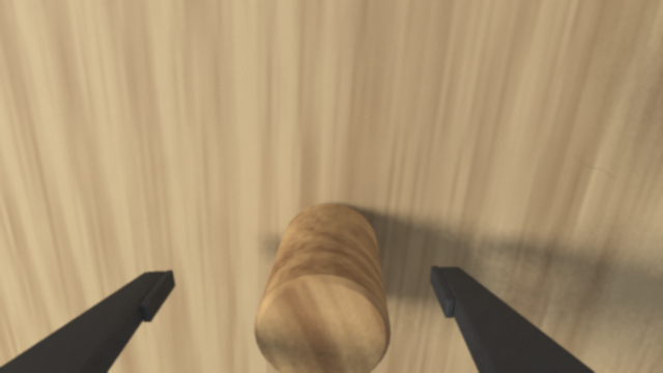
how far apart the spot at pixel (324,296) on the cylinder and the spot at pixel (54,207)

Roughly 11 centimeters in a straight line.

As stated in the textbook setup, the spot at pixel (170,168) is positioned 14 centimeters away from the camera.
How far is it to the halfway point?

It works out to 7 centimeters.

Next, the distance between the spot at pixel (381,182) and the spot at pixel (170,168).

I get 8 centimeters.

